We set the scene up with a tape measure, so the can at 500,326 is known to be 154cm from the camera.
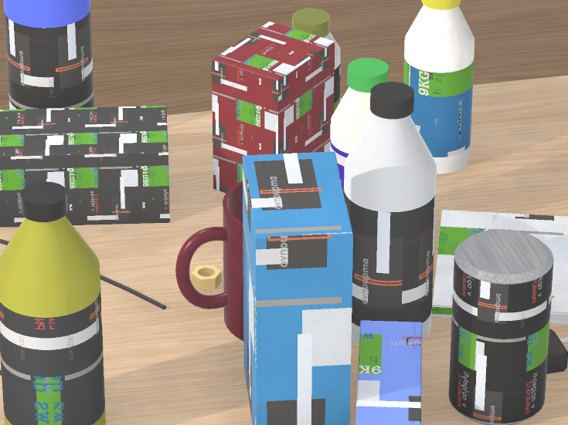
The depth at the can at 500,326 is 154cm.
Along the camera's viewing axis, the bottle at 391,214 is 160cm out.
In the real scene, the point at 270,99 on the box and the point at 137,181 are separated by 10cm, point to point.
